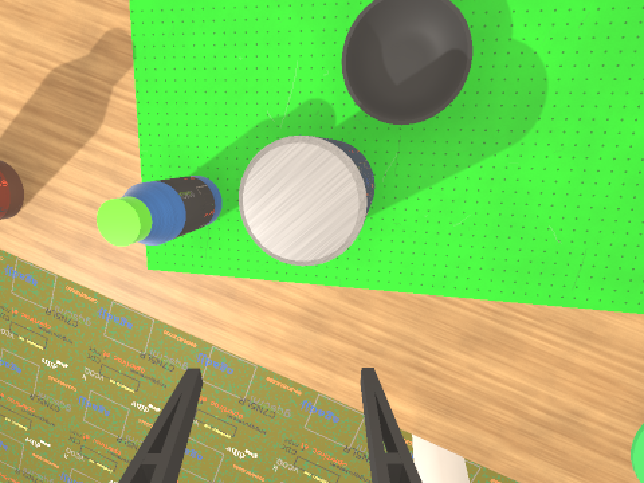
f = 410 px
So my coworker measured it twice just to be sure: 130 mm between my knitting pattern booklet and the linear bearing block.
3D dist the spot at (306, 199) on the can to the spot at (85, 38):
268 mm
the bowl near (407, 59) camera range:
298 mm
